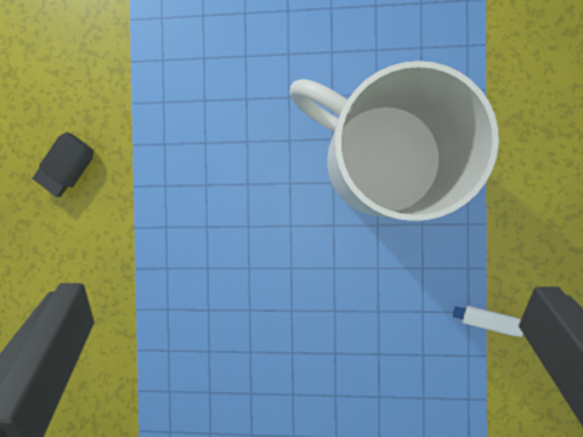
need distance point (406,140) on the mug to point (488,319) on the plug 0.142 m
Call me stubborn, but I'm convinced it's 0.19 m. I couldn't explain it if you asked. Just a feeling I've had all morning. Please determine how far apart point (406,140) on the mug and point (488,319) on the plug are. About 0.142 m, straight-line.
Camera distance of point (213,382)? About 0.346 m from the camera.
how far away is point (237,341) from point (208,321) About 0.028 m apart.
